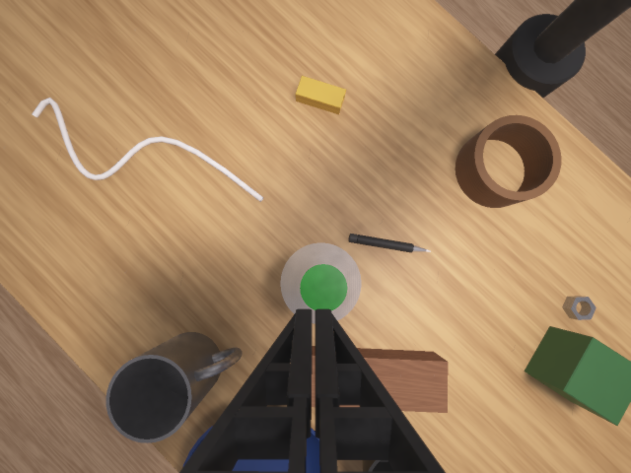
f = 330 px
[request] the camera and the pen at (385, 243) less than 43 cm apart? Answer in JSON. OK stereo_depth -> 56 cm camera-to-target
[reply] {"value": false}
